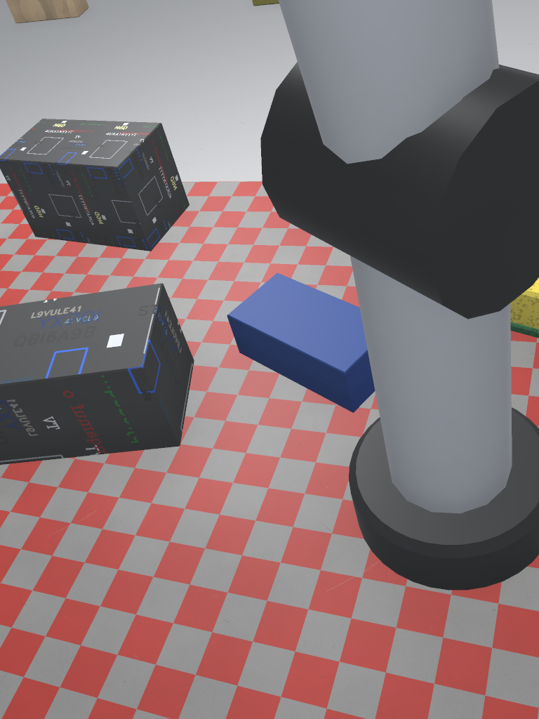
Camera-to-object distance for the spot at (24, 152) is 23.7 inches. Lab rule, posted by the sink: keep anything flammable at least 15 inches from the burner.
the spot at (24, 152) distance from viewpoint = 23.7 inches.
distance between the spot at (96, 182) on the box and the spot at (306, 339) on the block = 9 inches.
